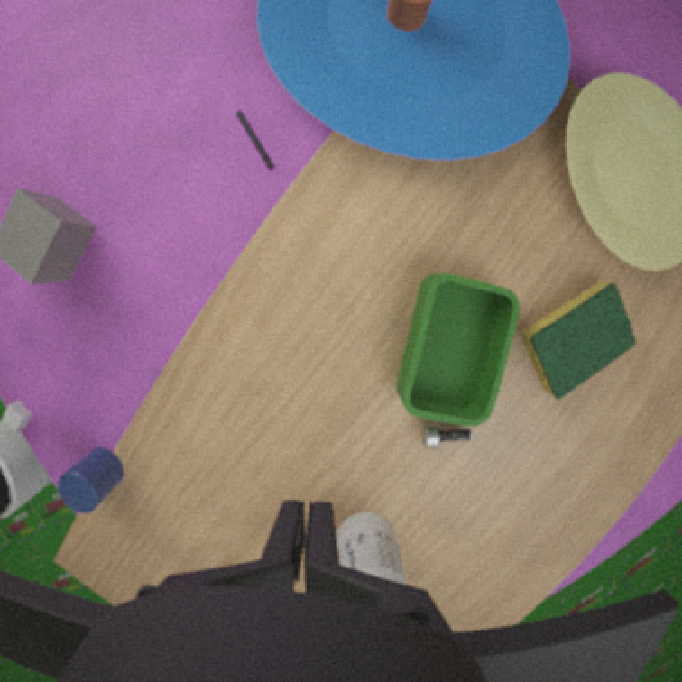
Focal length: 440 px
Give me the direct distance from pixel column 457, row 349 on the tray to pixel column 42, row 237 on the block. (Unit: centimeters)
32.2 cm.
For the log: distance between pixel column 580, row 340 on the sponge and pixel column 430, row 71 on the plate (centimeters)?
23.8 cm.
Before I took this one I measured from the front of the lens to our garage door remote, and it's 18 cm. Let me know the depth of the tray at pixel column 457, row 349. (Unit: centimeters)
32.7 cm.
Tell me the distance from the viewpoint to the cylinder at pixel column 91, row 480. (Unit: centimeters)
29.1 cm.
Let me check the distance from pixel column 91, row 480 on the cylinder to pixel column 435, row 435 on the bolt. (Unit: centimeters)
27 cm.
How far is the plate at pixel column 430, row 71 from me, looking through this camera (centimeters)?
28.9 cm.
